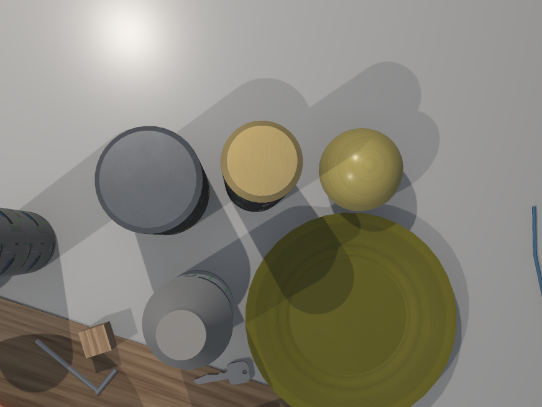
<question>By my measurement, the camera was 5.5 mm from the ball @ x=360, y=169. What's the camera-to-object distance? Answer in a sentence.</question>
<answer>That 5.5 mm doesn't fit this picture. I'd estimate 450 mm.</answer>
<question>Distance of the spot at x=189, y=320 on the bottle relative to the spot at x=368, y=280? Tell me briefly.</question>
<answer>206 mm</answer>
